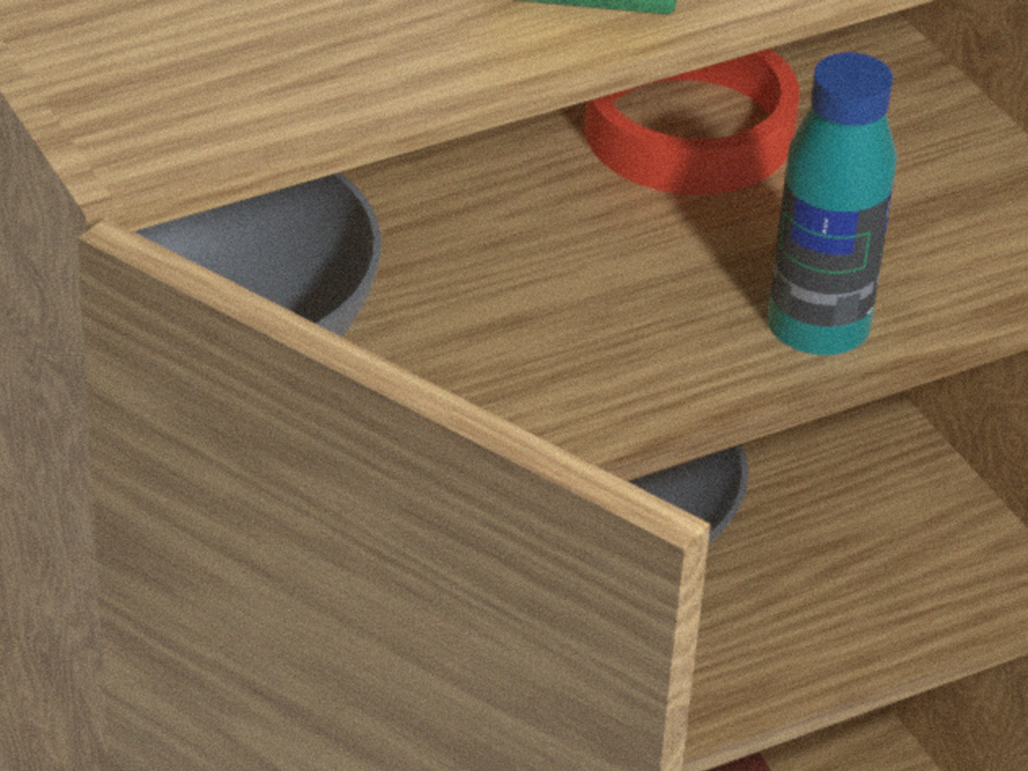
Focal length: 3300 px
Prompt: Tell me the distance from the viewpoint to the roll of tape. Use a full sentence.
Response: The z-distance from the camera to the roll of tape is 5 ft.

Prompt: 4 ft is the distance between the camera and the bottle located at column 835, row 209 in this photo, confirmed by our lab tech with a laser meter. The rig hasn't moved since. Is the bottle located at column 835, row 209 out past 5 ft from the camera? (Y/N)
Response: N

